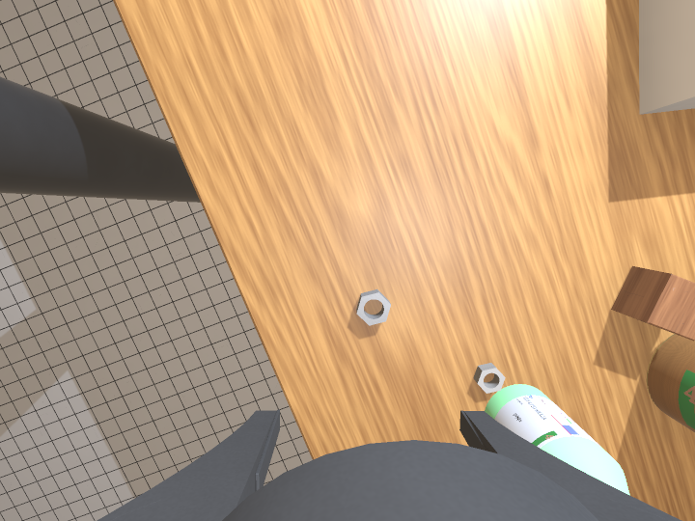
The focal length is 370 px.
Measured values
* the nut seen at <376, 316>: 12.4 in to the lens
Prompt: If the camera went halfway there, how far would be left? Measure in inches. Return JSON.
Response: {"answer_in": 6.2}

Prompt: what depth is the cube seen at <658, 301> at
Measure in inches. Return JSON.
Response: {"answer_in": 11.1}

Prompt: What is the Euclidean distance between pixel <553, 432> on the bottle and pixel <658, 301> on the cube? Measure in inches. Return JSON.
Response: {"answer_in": 5.1}

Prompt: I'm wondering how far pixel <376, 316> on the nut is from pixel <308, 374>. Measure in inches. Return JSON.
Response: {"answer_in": 3.2}

